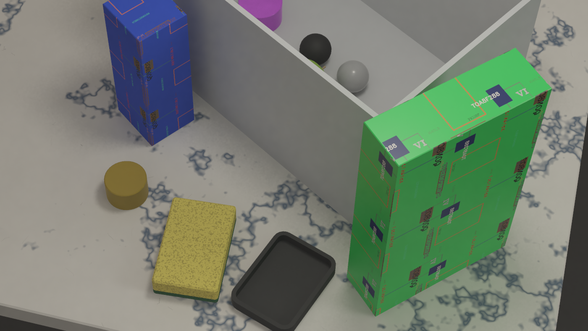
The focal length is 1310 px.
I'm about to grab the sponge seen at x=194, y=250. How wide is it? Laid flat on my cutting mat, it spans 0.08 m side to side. 0.08 m
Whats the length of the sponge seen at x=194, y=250 Approximately 0.12 m
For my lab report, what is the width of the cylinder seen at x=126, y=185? Approximately 0.05 m
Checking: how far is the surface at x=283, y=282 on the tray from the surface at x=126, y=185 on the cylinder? Approximately 0.22 m
